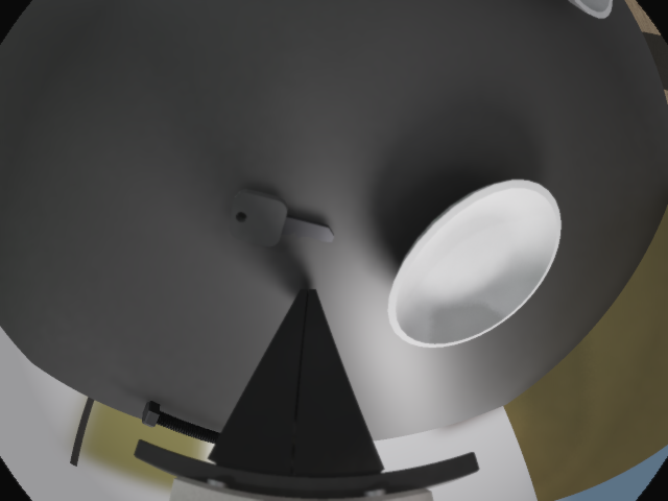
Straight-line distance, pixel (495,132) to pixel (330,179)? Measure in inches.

2.6in

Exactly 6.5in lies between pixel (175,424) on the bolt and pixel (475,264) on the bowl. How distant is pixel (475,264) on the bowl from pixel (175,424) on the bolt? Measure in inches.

6.5in

